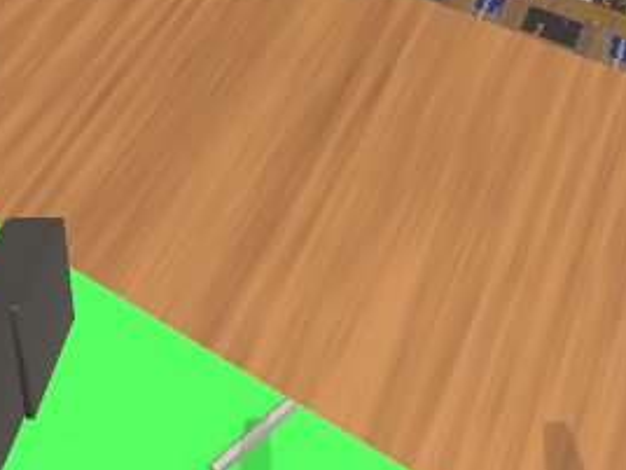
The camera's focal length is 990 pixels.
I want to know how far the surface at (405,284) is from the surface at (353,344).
32 millimeters
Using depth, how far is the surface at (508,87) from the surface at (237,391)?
182 millimeters
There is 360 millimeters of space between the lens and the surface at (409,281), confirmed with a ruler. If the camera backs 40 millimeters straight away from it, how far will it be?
400 millimeters
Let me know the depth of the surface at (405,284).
359 millimeters
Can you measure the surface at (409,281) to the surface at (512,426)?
61 millimeters
